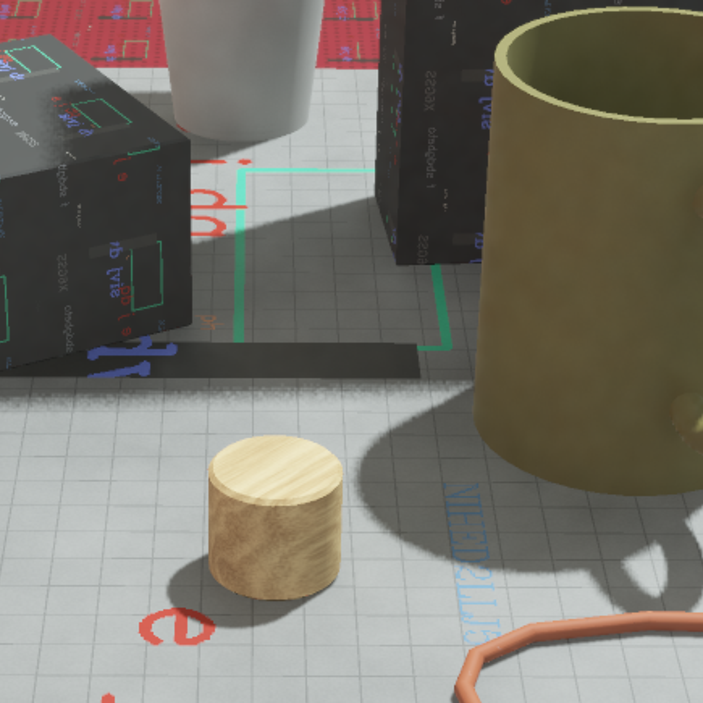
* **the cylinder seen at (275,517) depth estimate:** 0.572 m
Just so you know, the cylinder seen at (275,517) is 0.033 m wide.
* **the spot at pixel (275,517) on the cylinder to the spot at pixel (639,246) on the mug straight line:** 0.117 m
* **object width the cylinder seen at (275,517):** 0.033 m
